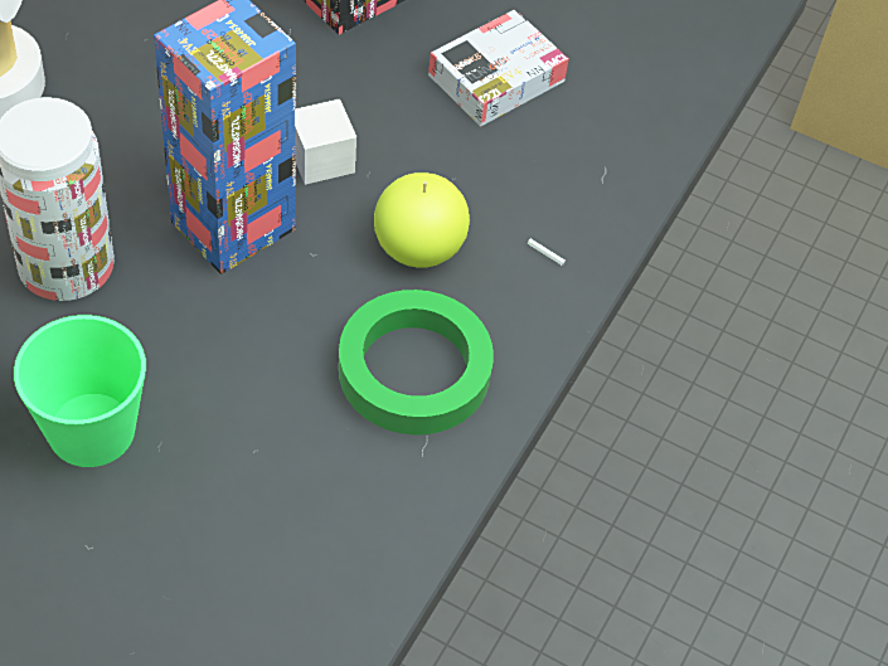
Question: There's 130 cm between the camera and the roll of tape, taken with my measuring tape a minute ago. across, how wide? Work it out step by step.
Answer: Depth = 130.0 cm (given)
Edge pixels: (339, 354), (490, 370)
Size in pixels = sqrt((490 - 339)**2 + (370 - 354)**2) = 152 px
Focal length ~ 1660 px
True size = depth * size in pixels / focal length = 130.0 * 152 / 1660 = 11.9 cm
